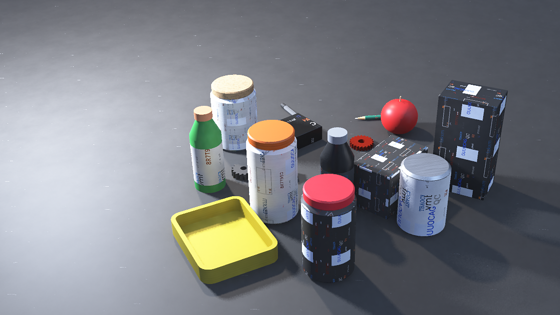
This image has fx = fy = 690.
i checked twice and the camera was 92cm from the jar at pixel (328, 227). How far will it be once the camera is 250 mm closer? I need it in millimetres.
670 mm

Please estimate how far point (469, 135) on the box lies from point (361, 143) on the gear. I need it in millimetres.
246 mm

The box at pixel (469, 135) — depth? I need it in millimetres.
1089 mm

